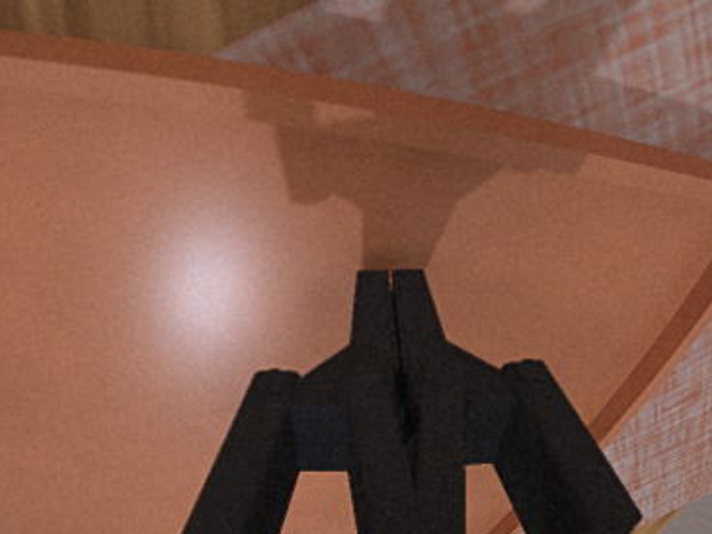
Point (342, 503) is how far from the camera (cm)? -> 21.3 cm
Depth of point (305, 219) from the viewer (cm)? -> 12.5 cm
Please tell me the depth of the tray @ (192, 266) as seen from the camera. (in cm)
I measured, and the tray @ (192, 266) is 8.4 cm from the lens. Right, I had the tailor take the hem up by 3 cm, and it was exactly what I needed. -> 8.4 cm
